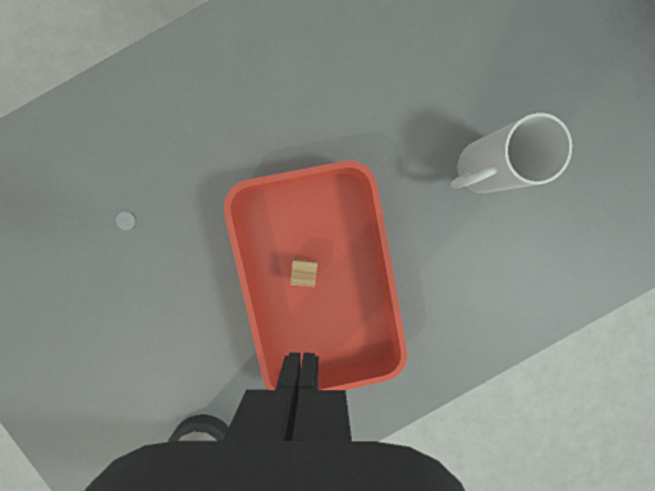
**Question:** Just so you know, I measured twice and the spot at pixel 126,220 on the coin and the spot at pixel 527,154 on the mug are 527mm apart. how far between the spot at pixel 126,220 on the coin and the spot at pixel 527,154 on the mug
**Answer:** It comes to 527mm.

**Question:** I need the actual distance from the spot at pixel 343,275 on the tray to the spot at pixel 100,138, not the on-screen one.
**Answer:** Straight line: 367mm.

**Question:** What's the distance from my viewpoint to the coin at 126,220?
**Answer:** The depth is 375mm.

